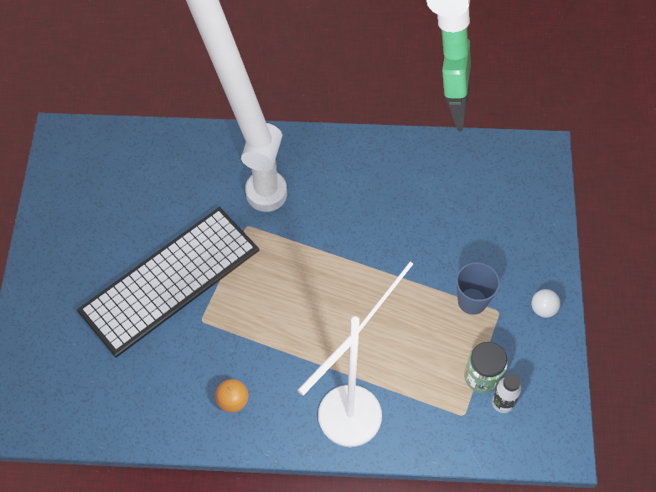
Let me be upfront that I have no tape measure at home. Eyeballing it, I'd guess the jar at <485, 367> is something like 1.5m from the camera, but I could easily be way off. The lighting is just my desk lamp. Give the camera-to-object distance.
About 1.9m.
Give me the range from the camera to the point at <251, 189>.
2.2m, roughly.
